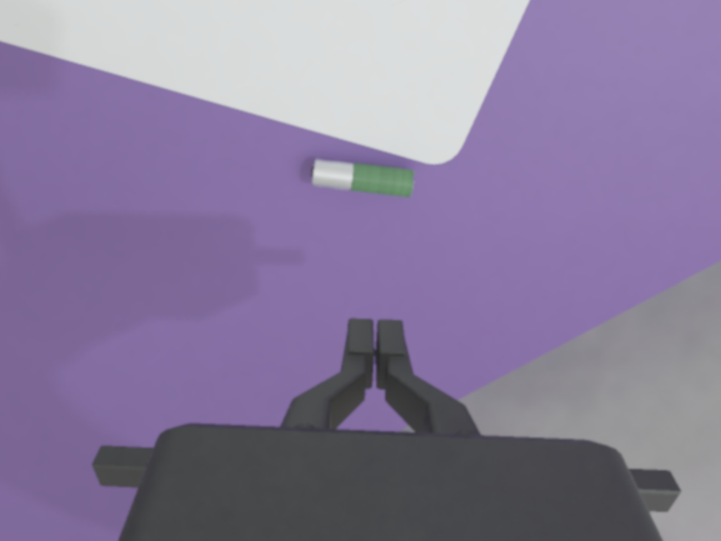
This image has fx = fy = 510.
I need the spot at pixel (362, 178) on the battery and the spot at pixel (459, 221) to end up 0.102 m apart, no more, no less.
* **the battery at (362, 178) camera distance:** 0.25 m.
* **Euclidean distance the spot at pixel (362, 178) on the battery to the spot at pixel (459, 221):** 0.064 m.
